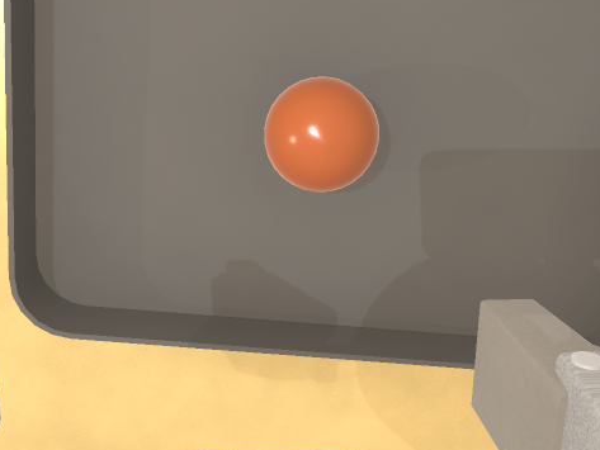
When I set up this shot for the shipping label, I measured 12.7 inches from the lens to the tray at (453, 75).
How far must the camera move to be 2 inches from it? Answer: That comes to 10.7 inches.
